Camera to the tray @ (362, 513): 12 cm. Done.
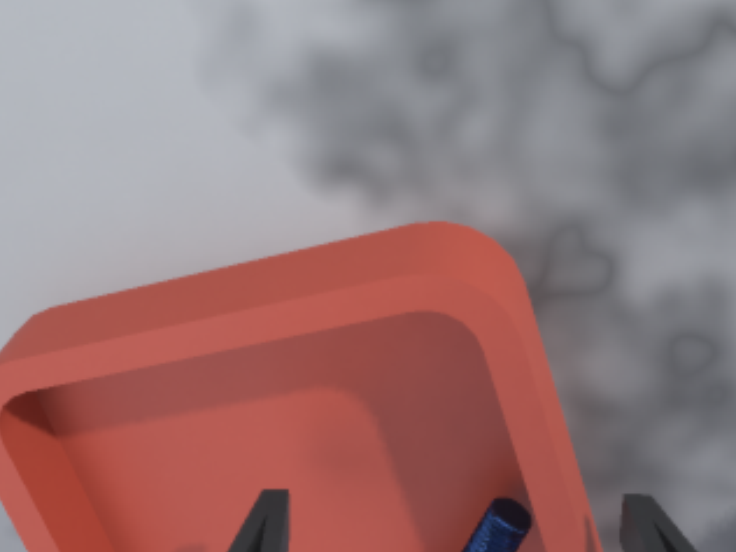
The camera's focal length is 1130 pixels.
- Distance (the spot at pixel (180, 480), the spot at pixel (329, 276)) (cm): 3.4
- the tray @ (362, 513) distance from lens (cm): 12
